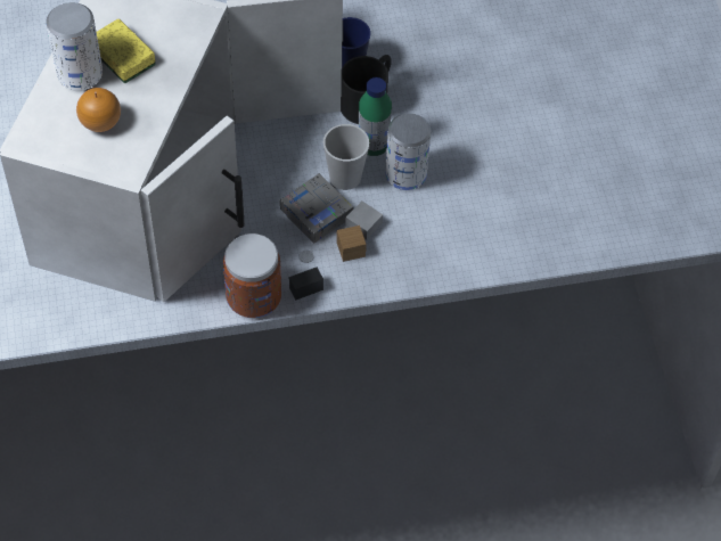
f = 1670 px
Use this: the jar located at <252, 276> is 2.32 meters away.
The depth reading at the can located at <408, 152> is 2.45 meters.
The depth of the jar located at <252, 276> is 2.32 meters.
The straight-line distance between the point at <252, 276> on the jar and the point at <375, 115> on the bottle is 0.34 meters.
